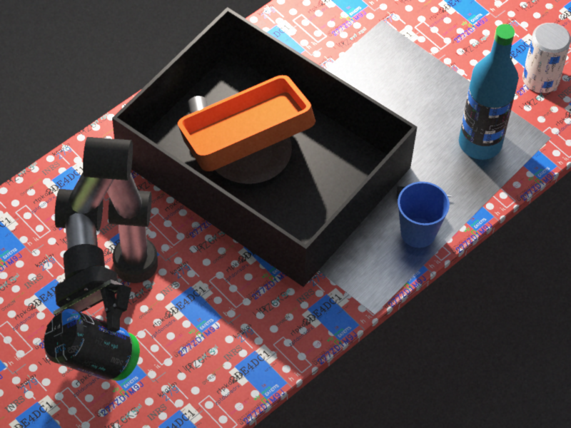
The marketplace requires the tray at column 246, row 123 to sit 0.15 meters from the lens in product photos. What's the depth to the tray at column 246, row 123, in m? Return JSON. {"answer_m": 2.71}
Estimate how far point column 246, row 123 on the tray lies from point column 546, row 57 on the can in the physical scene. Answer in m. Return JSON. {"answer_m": 0.53}
